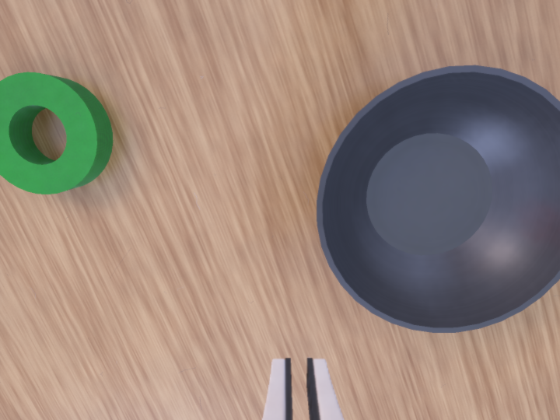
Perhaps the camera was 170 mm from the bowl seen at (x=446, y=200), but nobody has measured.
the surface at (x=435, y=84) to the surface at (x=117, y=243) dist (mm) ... 203
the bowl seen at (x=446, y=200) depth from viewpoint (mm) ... 226
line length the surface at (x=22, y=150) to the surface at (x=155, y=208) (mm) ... 79
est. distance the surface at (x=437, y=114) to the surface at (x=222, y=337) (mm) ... 189
